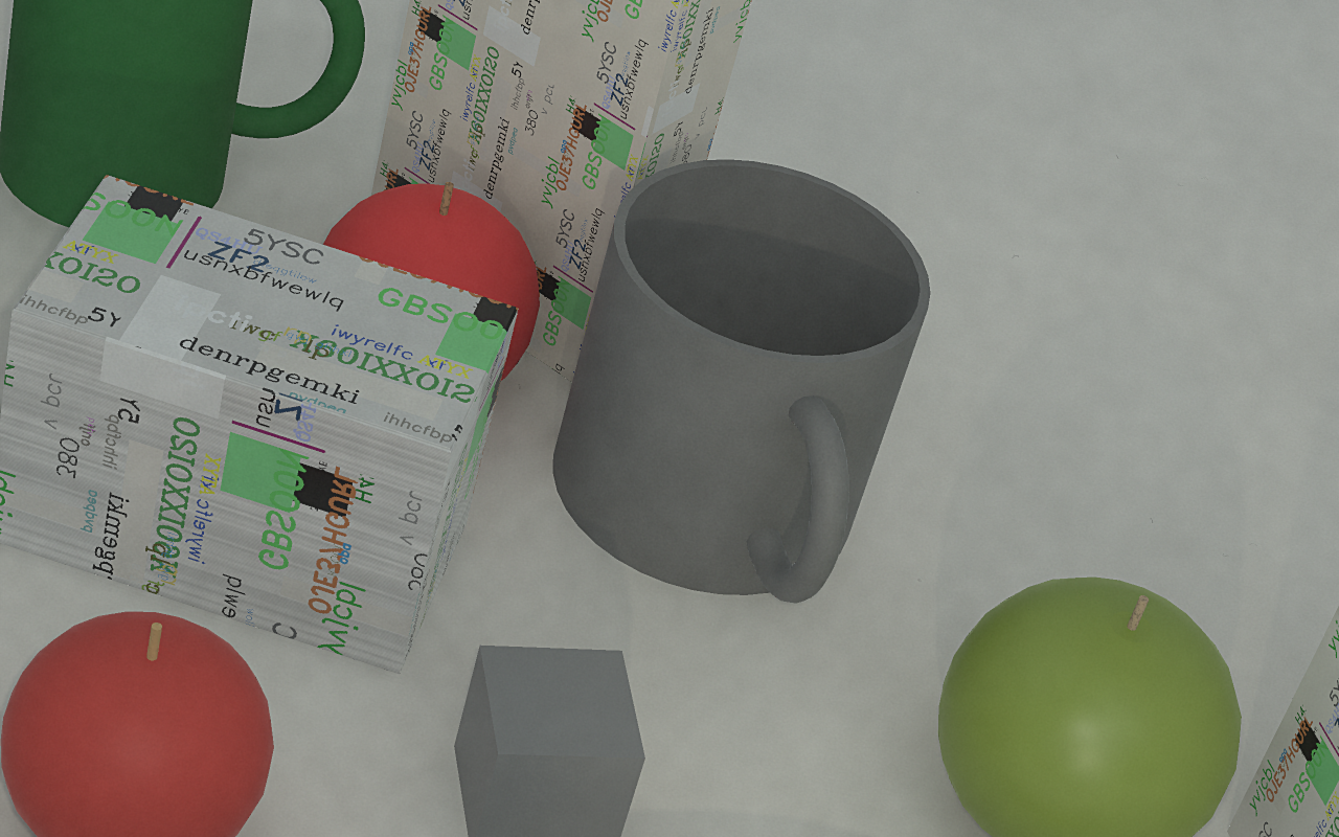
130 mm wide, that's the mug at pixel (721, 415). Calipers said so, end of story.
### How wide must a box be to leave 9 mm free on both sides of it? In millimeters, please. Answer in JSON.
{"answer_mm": 148}

